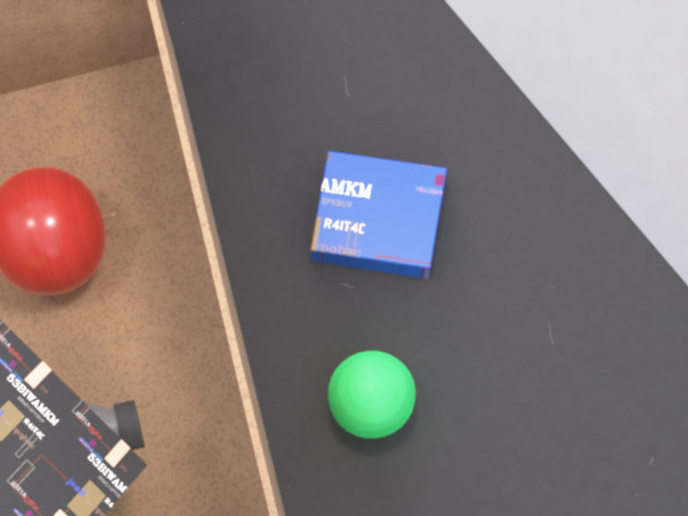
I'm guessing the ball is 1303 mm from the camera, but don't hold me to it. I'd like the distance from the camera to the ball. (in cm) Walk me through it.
Real span ≈ 5.5 cm
Edge pixels: (329, 394), (414, 394)
Apparent span = 414 − 329 = 85 px
Focal length ≈ 1570 px
Depth = focal length × real span ÷ apparent span = 1570 × 5.5 ÷ 85 = 101.6 cm
